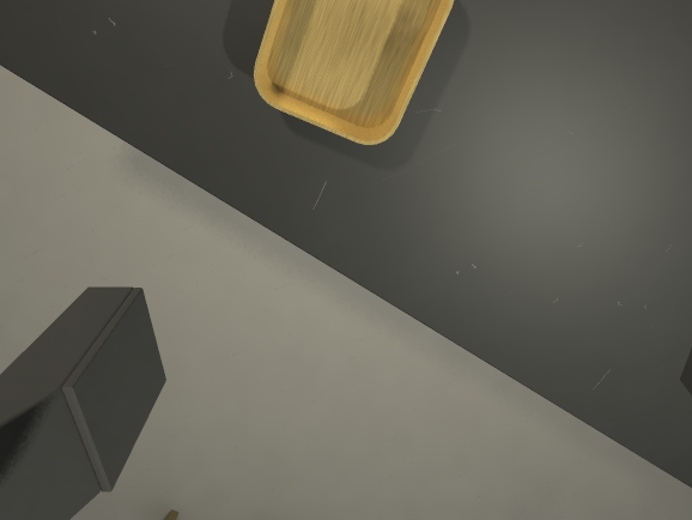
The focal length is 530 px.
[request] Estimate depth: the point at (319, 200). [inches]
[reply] around 17.1 inches
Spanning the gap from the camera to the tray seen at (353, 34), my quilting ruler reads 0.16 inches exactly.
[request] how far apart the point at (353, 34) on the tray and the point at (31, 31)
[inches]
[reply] around 8.9 inches
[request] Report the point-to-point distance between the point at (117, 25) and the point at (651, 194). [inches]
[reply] around 16.8 inches
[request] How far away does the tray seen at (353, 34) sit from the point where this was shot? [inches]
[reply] I think there's been a mix-up: it looks like 14.6 inches, not 0.16 inches.
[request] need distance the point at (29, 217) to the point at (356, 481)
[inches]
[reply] around 54.2 inches
